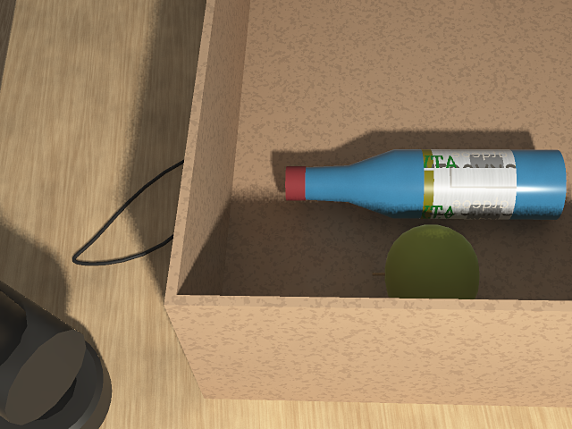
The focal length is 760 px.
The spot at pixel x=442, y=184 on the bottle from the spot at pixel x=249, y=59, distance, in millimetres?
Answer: About 269mm apart.
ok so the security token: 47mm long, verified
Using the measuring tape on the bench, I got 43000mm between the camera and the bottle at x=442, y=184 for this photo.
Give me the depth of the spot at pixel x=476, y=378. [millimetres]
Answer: 539mm from the camera.
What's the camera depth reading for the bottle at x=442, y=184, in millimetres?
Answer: 43000mm can't be right. It looks like about 628mm.
